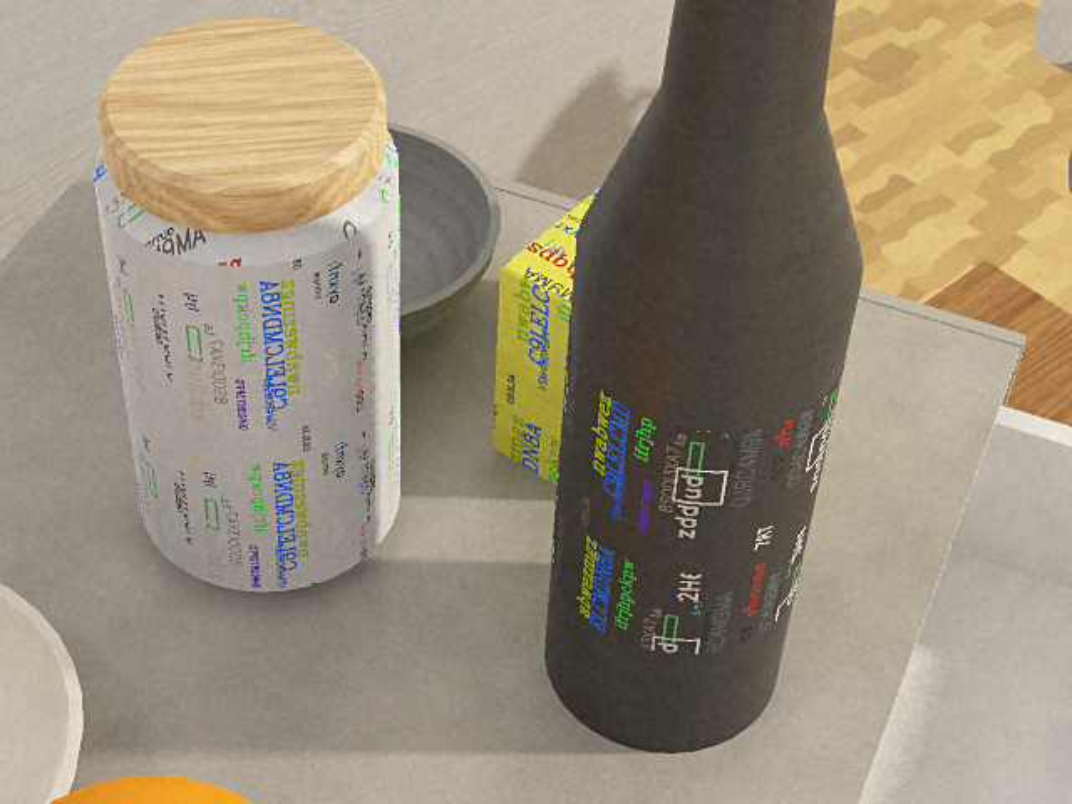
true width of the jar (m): 0.07
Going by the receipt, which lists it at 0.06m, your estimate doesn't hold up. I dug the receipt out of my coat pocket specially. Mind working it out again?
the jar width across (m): 0.06
